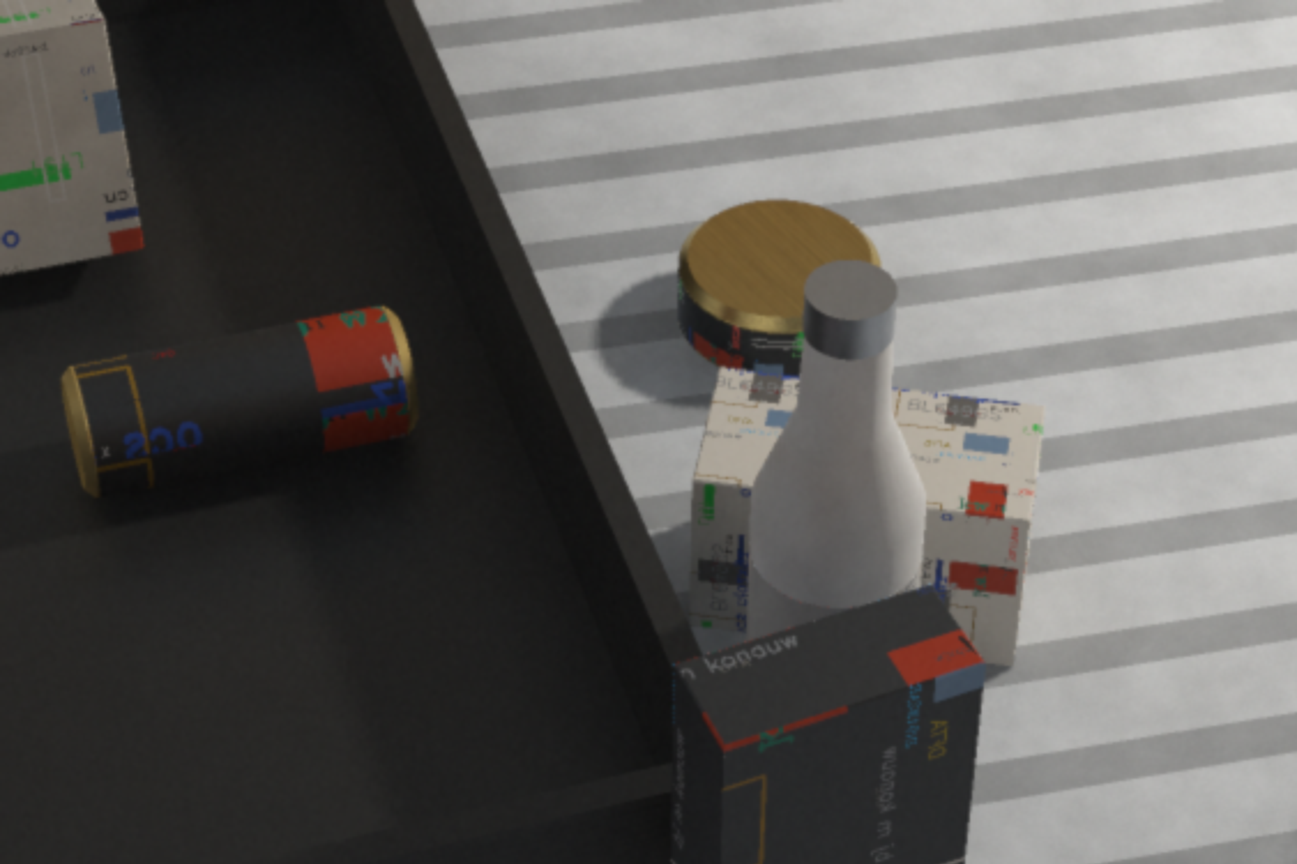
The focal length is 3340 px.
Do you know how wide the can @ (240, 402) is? 0.052 m
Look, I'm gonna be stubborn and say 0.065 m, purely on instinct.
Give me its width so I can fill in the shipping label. 0.052 m
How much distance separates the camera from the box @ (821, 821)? 1.07 m
